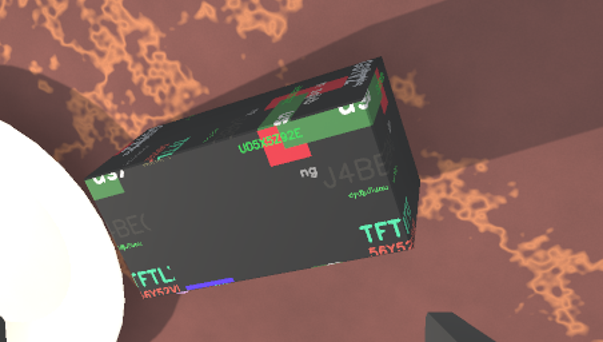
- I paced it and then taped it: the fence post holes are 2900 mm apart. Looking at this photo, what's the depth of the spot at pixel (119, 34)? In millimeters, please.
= 298
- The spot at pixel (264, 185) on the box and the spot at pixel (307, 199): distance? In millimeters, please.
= 18
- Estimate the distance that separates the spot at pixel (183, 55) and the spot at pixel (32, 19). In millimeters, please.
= 84
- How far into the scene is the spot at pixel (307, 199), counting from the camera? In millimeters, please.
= 238
